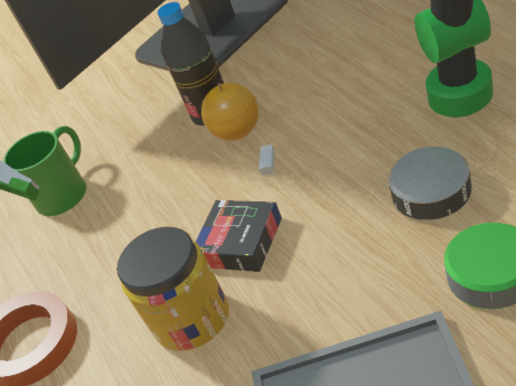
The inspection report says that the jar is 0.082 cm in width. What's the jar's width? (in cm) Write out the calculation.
0.082 cm can't be right, so I'll go by the picture.
Depth ≈ 74.0 cm
Edge pixels: (138, 312), (209, 265)
Apparent span = √((209 − 138)² + (312 − 265)²) = 85 px
Focal length ≈ 760 px
Physical span = depth × apparent span ÷ focal length = 74.0 × 85 ÷ 760 = 8.3 cm
